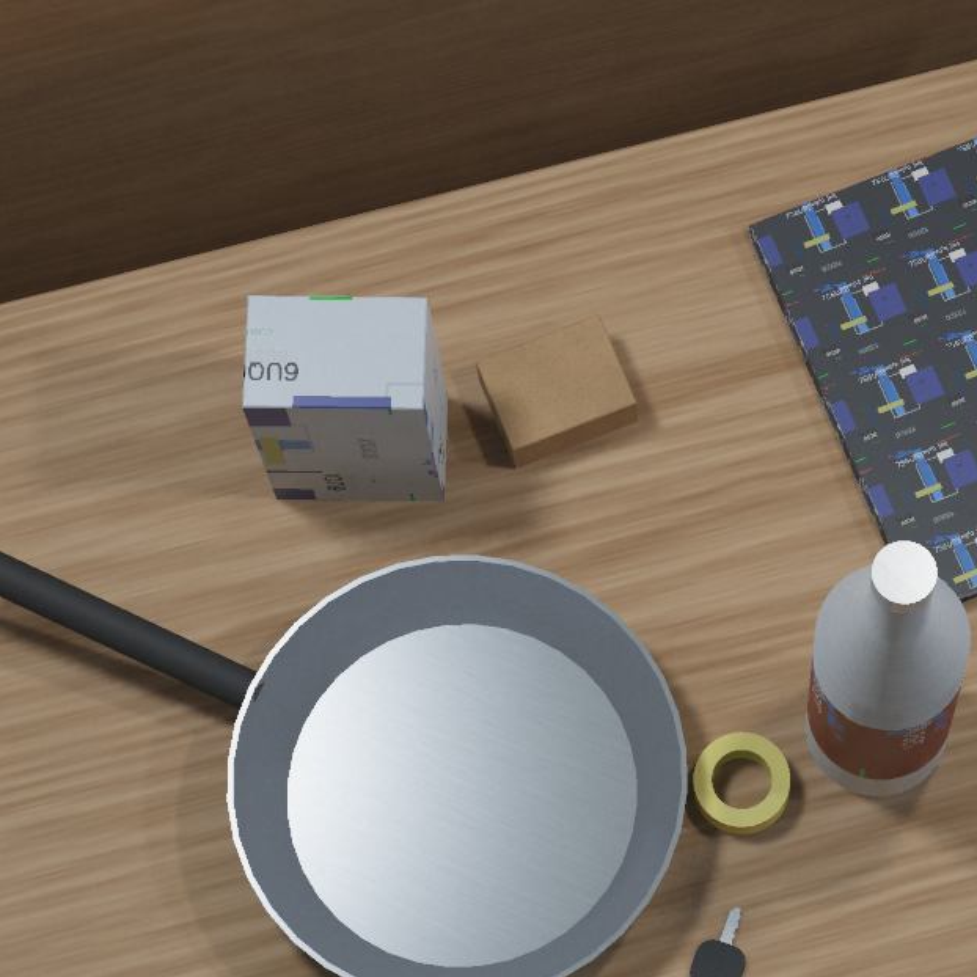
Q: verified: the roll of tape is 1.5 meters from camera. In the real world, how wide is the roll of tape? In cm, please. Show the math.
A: Distance from the camera = 150.0 cm (from the question)
Edges: (695, 783), (789, 783)
Span in pixels = 789 − 695 = 94 px
Focal length ≈ 3780 px
Actual span = distance from the camera × span in pixels ÷ focal length = 150.0 × 94 ÷ 3780 = 3.7 cm
